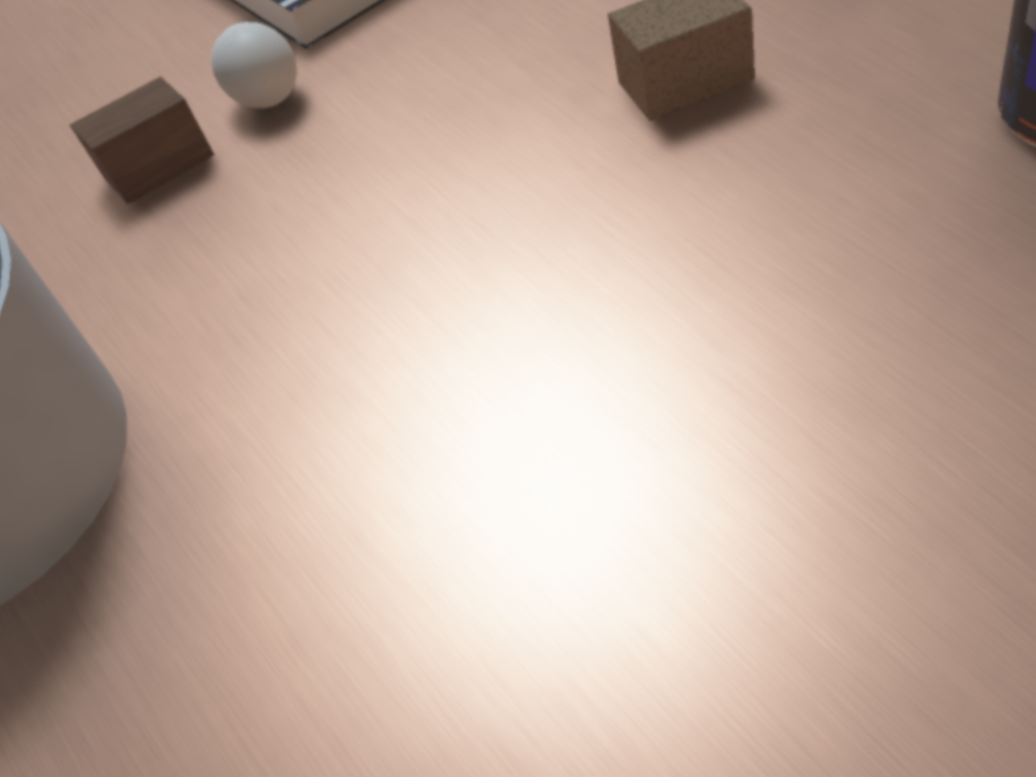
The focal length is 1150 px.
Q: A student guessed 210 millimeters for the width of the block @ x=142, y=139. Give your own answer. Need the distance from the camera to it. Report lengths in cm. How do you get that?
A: Physical span ≈ 5.3 cm
Endpoints: (96, 165), (191, 112)
Span in the image = √((191 - 96)² + (165 - 112)²) = 109 px
Depth = focal length · physical span / span in the image = 1150 · 5.3 / 109 = 55.9 cm
